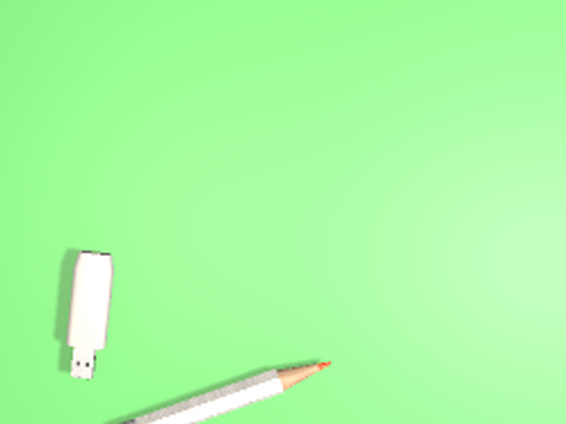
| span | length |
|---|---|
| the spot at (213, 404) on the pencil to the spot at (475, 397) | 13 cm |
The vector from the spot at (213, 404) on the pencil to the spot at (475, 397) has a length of 13 cm.
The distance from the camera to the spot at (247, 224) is 34 cm.
